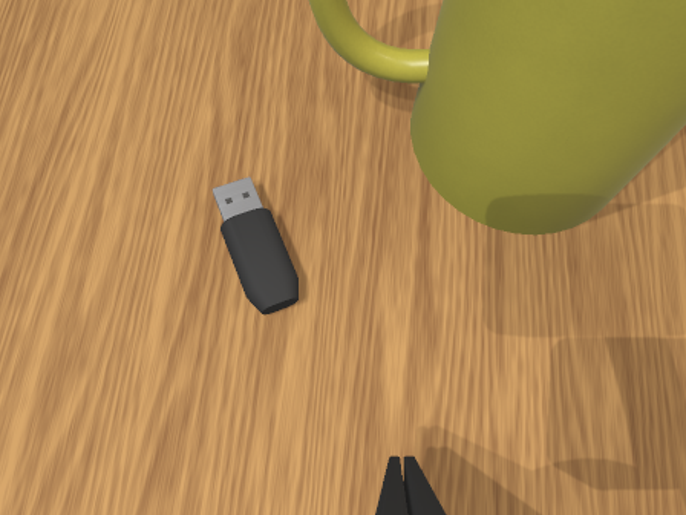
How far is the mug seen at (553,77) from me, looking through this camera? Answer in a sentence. That's 5.3 in.
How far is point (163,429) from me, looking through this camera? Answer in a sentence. Its depth is about 6.7 in.
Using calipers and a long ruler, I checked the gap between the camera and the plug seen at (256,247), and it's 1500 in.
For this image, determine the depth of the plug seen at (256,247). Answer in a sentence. It looks closer to 7.1 in, so I'd double-check that 1500 in.
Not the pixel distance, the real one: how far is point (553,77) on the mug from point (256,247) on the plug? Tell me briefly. Somewhere around 3.6 in.
